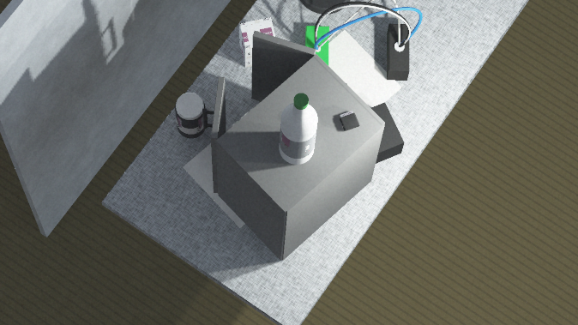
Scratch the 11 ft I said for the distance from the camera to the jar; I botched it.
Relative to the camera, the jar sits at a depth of 13.1 ft.
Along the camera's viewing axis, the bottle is 11.5 ft out.
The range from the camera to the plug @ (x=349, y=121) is 12.2 ft.
